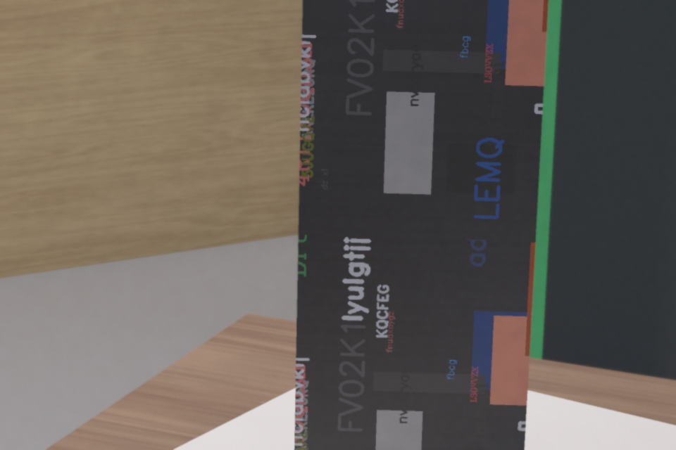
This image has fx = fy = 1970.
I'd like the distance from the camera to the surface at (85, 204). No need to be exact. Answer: 3.4 metres
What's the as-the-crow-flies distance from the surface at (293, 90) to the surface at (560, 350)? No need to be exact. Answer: 1 metre
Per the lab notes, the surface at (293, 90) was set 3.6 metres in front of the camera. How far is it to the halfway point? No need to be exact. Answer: 1.8 metres
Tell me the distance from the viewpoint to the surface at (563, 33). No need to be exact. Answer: 2.6 metres
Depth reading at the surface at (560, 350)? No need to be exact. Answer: 2.8 metres
